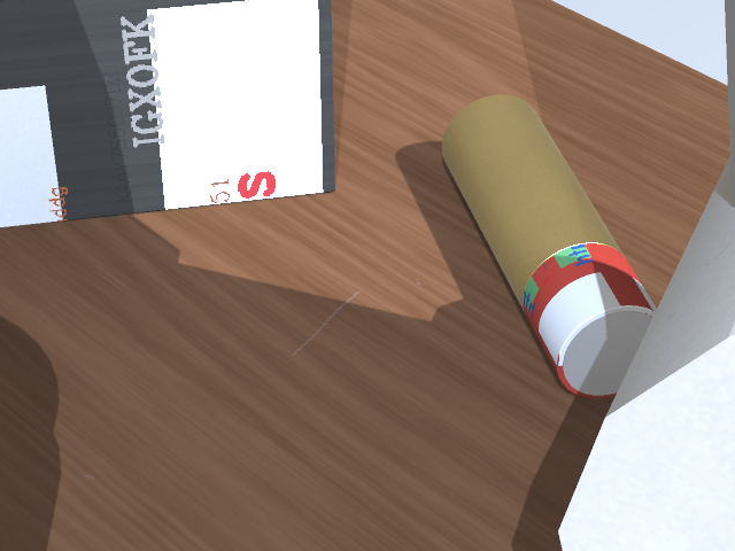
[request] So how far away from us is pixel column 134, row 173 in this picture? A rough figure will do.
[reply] 0.37 m.
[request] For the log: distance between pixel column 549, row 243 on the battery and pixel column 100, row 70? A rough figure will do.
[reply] 0.09 m.
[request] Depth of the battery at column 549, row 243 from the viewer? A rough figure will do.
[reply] 0.34 m.
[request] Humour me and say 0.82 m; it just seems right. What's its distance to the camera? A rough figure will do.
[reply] 0.34 m.
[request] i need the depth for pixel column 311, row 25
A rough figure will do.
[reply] 0.36 m.
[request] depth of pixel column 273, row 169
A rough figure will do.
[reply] 0.38 m.
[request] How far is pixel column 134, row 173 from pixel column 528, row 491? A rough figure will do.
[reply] 0.11 m.
